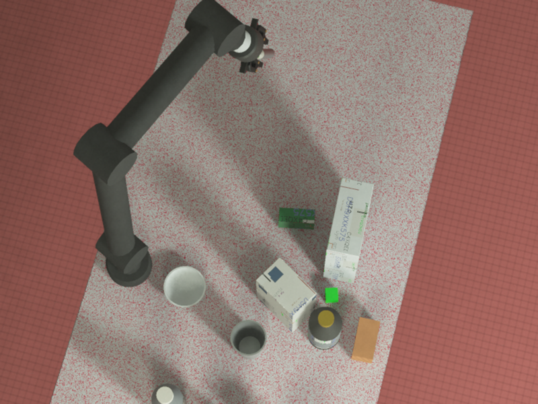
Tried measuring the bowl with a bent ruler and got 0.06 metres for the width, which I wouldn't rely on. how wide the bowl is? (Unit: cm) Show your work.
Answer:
Depth ≈ 272.9 cm
Opposite edges: (169, 301), (198, 272)
Apparent span = sqrt((198 - 169)^2 + (301 - 272)^2) = 41 px
Focal length ≈ 1380 px
Real span = depth * apparent span / focal length = 272.9 * 41 / 1380 = 8.1 cm
